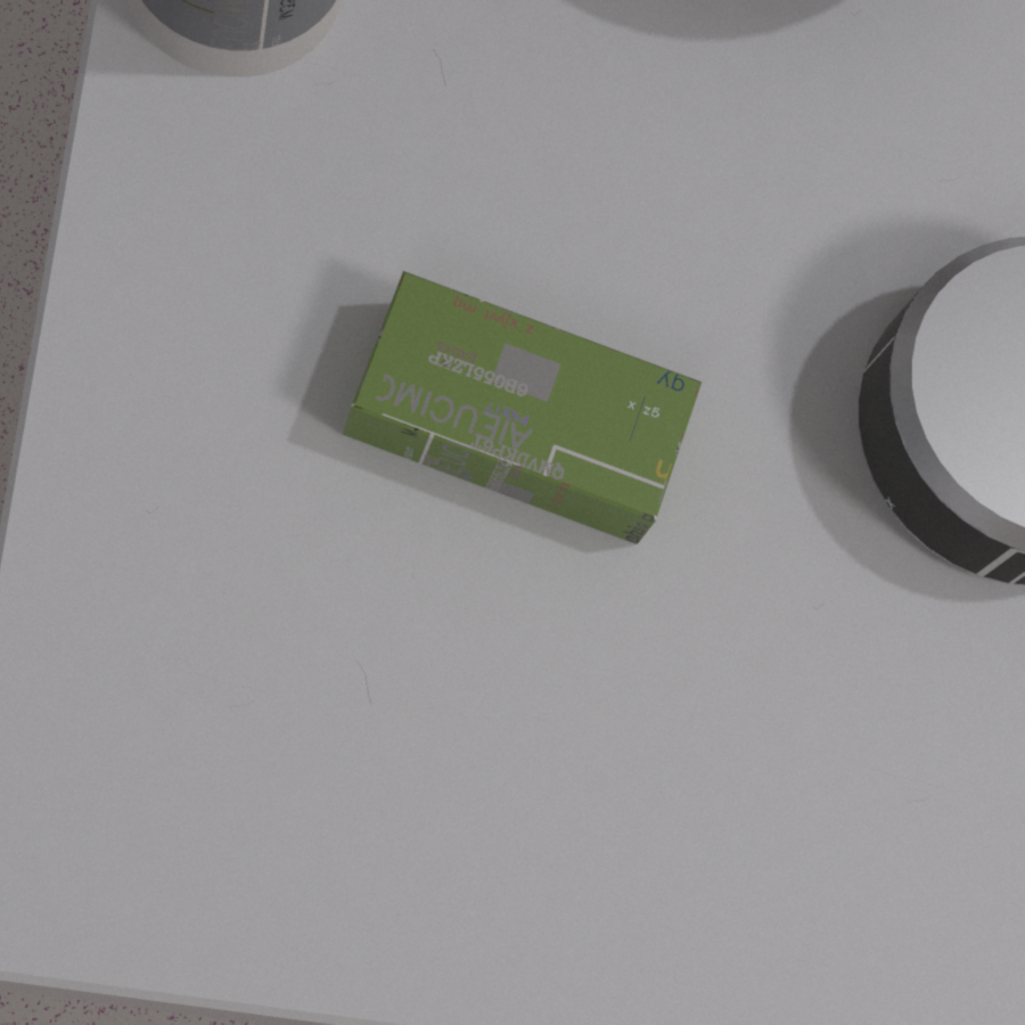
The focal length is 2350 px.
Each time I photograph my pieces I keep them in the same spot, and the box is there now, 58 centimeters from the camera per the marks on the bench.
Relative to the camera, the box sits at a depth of 58 centimeters.
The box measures 4.3 centimeters across.
